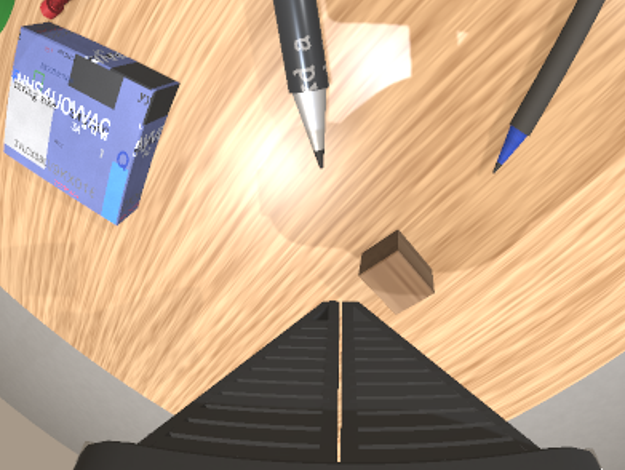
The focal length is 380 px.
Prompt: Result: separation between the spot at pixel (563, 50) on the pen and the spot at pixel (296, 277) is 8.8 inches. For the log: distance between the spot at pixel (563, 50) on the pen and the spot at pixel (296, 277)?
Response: Straight line: 8.8 inches.

